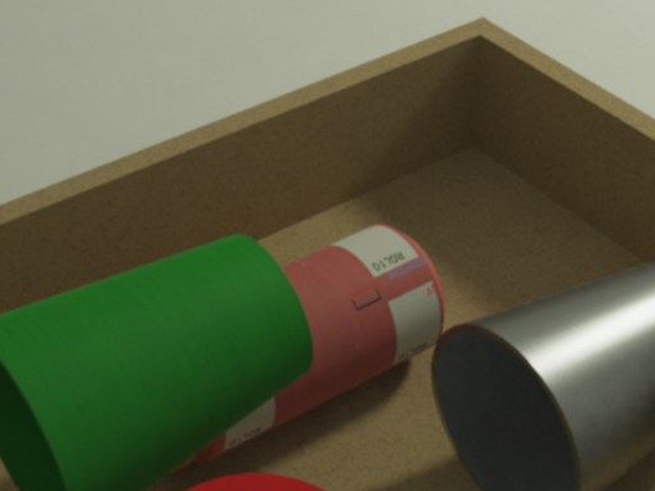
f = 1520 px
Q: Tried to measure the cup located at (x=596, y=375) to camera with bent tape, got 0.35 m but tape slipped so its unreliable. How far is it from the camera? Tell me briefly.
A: About 0.59 m.
